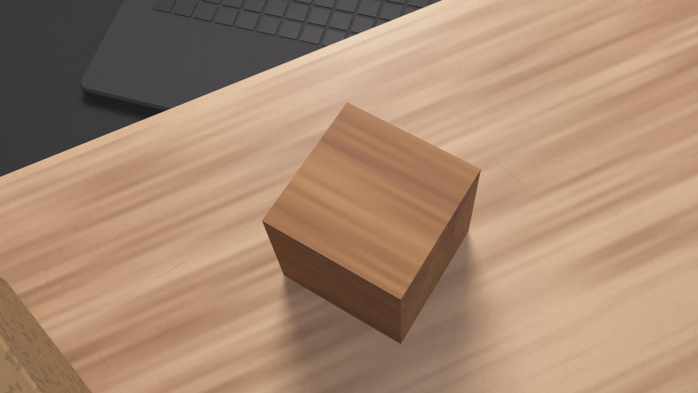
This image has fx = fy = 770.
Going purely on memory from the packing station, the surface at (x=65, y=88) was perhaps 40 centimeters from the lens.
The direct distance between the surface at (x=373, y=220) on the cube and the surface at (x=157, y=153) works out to 9.2 centimeters.
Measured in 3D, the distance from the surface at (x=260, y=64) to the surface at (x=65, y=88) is 16.7 centimeters.
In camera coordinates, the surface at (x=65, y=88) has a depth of 64.6 centimeters.
